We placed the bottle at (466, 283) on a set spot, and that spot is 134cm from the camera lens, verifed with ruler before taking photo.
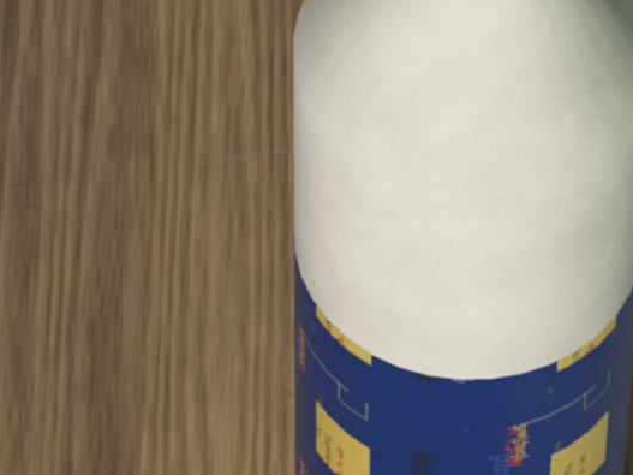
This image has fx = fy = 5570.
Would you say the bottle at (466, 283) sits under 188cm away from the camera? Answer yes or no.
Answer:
Yes
